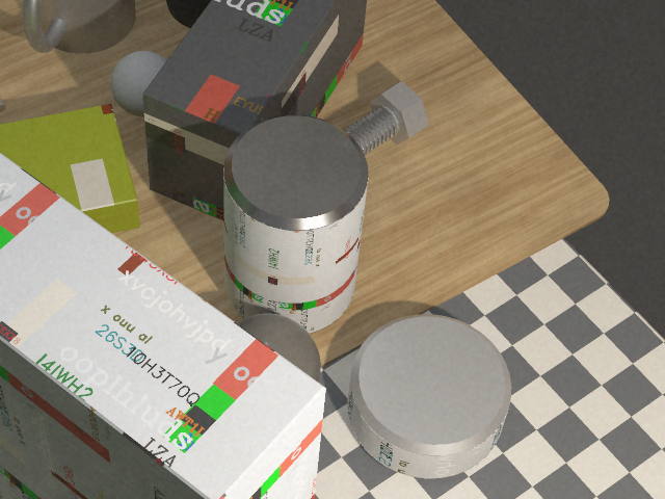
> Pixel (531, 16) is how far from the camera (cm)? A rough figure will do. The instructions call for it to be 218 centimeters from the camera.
217 centimeters
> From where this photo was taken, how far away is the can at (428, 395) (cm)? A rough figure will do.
78 centimeters
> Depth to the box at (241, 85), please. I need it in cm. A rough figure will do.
82 centimeters
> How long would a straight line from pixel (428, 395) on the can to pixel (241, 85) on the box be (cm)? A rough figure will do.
20 centimeters
